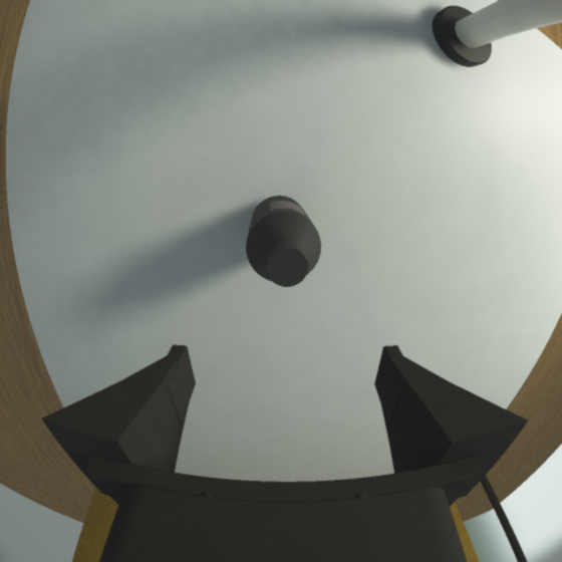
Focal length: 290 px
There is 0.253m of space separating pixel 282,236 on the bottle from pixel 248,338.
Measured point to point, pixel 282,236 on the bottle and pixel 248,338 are 0.253m apart.
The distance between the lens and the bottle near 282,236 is 0.247m.
